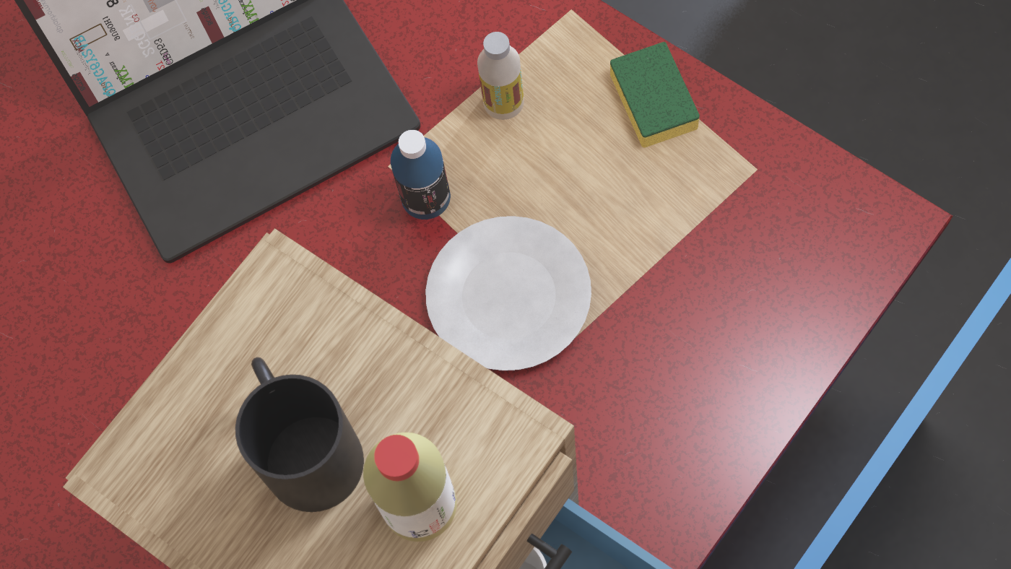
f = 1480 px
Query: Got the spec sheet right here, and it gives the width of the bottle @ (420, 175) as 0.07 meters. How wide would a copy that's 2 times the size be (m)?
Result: 0.14 meters.
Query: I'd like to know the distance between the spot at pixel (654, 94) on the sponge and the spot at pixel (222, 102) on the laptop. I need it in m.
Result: 0.65 meters.
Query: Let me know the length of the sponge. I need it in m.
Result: 0.14 meters.
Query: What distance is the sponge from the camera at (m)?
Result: 2.16 meters.
